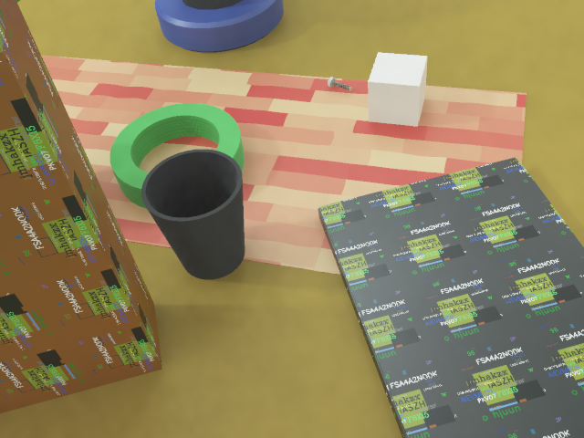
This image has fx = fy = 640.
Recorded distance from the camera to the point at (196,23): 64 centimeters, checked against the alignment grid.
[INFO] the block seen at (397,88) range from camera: 53 centimeters.
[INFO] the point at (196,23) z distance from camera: 64 centimeters.
